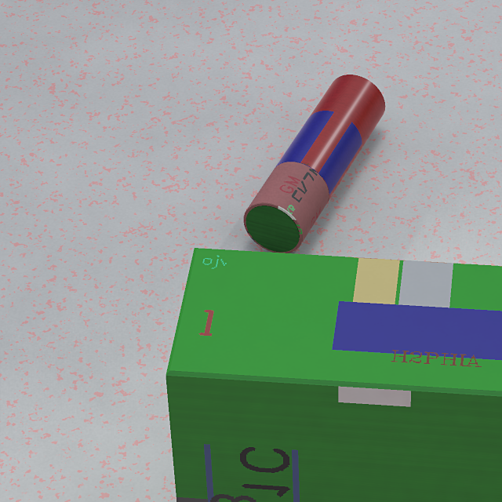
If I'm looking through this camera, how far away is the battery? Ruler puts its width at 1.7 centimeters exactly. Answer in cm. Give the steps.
Actual size = 1.7 cm (as stated)
Edge pixels: (289, 146), (340, 180)
Size in pixels = sqrt((340 - 289)^2 + (180 - 146)^2) = 61 px
Focal length: about 2140 px
Depth = focal length * actual size / size in pixels = 2140 * 1.7 / 61 = 59.6 cm
